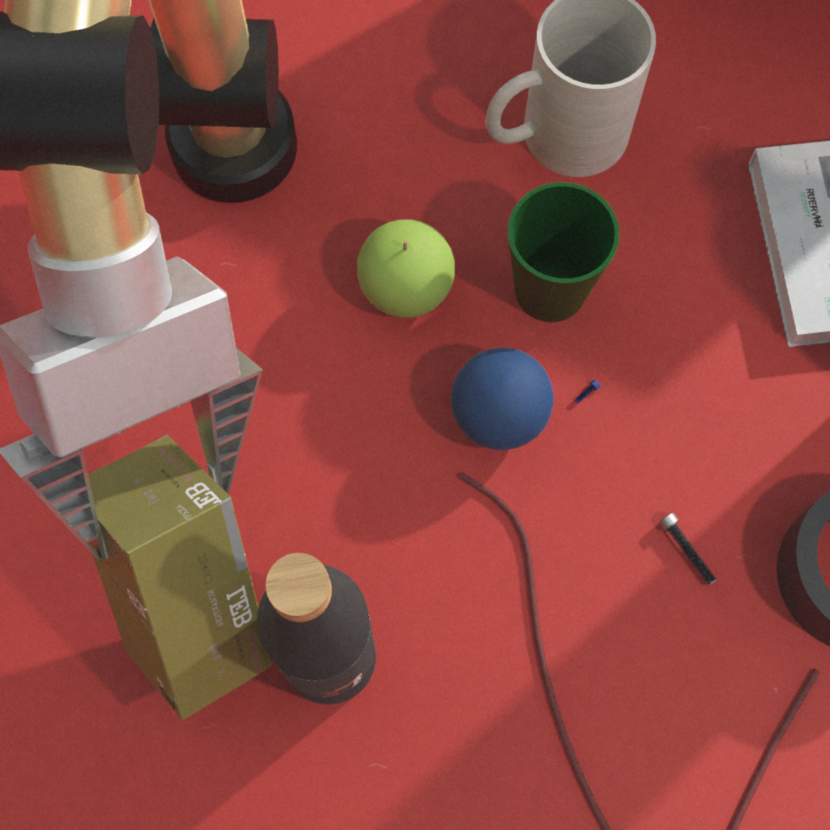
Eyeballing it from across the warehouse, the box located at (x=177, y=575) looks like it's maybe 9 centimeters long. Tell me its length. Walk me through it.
Depth ≈ 76.5 cm
Endpoints: (135, 450), (221, 696)
Apparent size = √((221 − 135)² + (696 − 450)²) = 261 px
Focal length ≈ 1330 px
Actual size = depth × apparent size ÷ focal length = 76.5 × 261 ÷ 1330 = 15.0 cm
